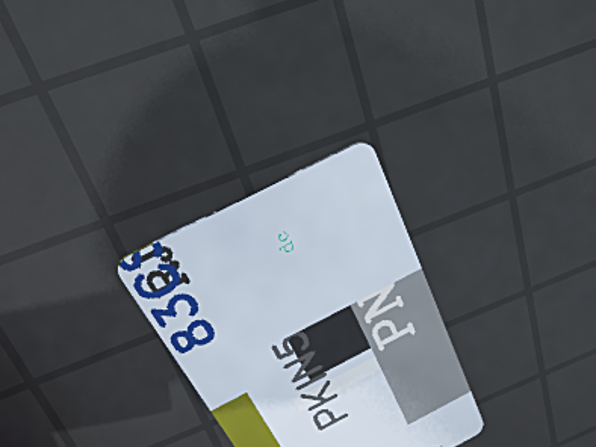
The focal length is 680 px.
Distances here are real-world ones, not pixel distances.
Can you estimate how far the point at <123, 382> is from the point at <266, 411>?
32 millimetres
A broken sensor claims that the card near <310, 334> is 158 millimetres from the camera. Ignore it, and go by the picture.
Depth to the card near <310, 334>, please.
146 millimetres
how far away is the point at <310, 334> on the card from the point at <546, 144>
64 millimetres
